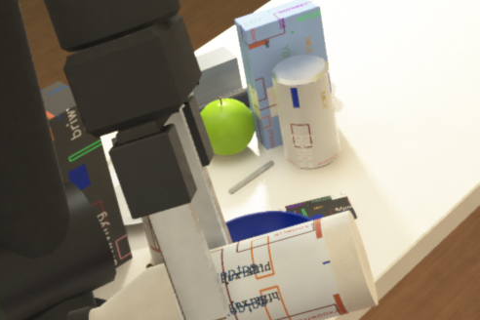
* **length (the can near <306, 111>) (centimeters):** 13.4
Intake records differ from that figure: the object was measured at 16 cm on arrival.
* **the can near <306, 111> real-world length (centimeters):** 16
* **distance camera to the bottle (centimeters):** 76.6
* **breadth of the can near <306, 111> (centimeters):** 7.6
